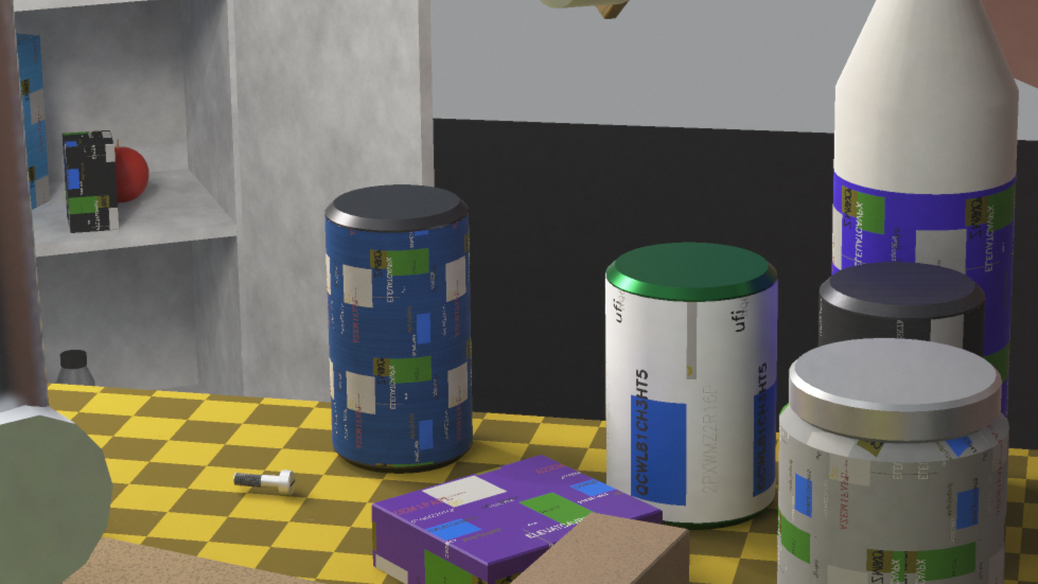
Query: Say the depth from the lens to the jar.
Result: 96.7 centimeters.
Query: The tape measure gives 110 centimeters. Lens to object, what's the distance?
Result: 110 centimeters.
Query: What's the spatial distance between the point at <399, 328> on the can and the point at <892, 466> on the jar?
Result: 35.2 centimeters.
